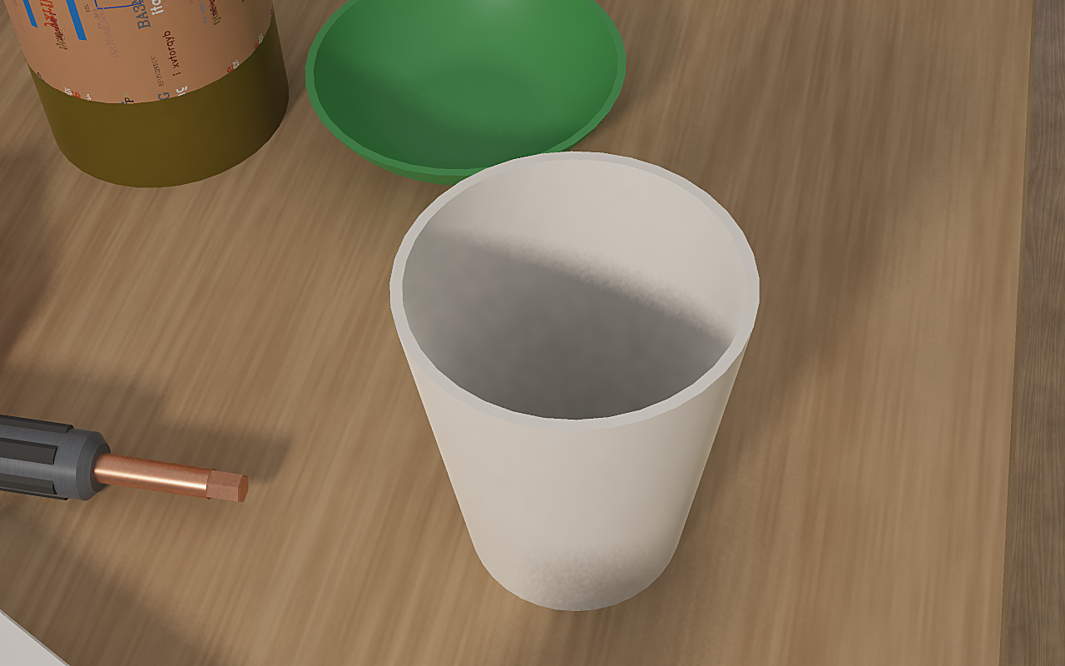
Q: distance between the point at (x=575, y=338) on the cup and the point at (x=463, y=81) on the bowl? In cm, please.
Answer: 16.5
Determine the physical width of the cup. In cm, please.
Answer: 8.4
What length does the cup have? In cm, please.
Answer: 12.1
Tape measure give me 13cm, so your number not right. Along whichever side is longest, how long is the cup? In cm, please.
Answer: 13
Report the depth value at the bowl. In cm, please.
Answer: 60.9
